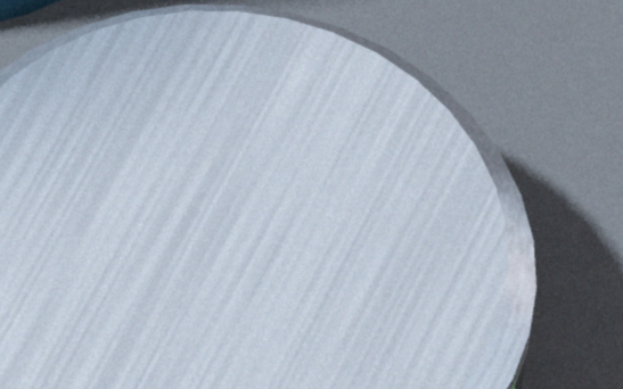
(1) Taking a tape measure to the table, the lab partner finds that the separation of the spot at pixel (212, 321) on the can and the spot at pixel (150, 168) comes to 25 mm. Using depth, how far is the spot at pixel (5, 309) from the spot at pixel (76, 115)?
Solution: 32 mm
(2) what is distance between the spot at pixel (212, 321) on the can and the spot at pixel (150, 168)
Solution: 25 mm
